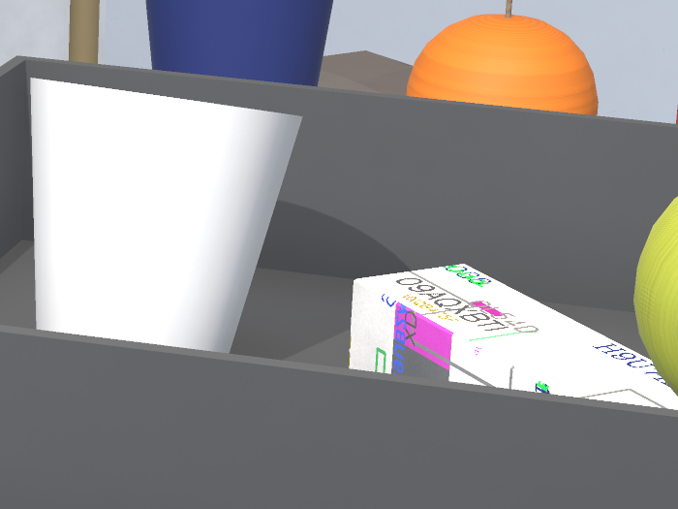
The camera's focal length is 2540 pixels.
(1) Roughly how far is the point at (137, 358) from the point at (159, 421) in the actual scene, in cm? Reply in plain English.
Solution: Close to 1.8 cm.
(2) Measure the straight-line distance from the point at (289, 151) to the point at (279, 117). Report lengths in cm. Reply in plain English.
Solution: Looks like 2 cm.
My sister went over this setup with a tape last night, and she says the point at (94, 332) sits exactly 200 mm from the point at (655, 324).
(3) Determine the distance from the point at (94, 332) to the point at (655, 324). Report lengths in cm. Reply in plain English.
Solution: I get 20 cm.
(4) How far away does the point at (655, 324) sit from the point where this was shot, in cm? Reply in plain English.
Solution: The camera is 70 cm from the point at (655, 324).
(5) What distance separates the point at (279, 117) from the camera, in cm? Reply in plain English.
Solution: 81.7 cm from the camera.
